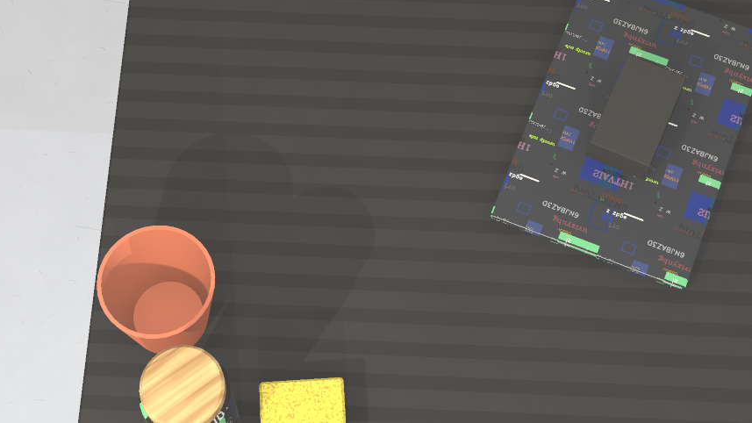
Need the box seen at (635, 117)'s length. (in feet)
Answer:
0.3
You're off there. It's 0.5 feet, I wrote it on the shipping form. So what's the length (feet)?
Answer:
0.5
